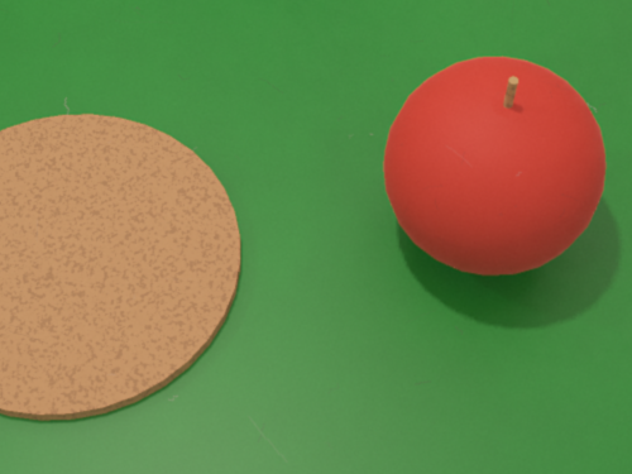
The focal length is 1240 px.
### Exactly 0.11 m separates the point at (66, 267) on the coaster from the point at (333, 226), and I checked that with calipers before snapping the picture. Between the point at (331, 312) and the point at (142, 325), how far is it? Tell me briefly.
I get 0.075 m.

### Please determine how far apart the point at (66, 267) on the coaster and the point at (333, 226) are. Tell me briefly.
According to the information above, 0.11 m.

